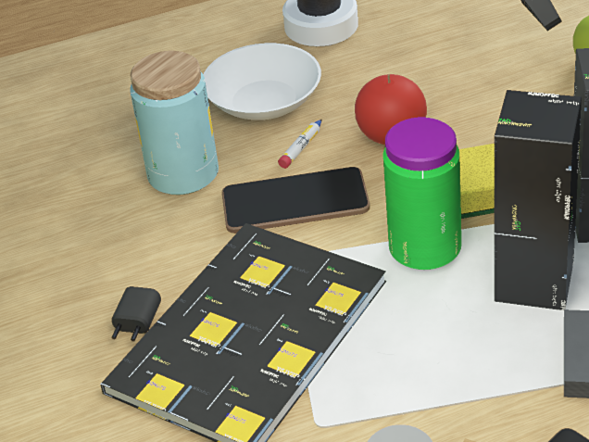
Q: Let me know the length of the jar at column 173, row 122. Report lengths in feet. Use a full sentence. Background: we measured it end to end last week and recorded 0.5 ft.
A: Along its longest axis, the jar at column 173, row 122 measures 0.5 ft.
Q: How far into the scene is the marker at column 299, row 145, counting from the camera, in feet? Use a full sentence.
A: The distance between the lens and the marker at column 299, row 145 is 4.8 ft.
